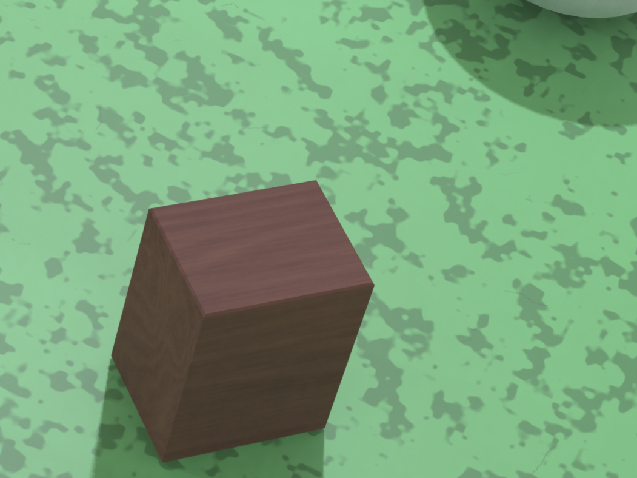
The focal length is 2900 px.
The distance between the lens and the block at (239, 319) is 67 cm.
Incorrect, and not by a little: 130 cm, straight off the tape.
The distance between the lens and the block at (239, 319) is 130 cm.
